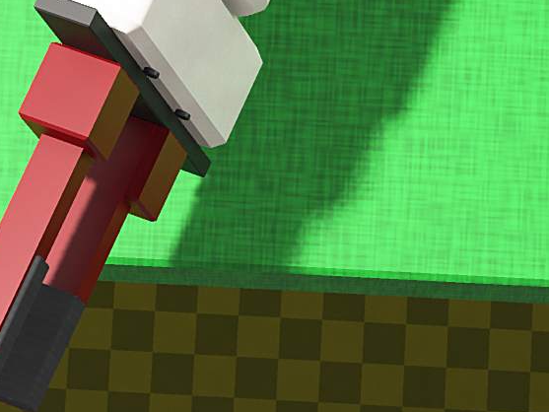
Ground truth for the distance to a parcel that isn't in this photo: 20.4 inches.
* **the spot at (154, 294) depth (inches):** 88
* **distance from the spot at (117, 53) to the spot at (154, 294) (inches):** 42.1
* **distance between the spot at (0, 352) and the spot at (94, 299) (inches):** 42.1
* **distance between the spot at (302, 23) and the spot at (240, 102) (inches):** 2.7
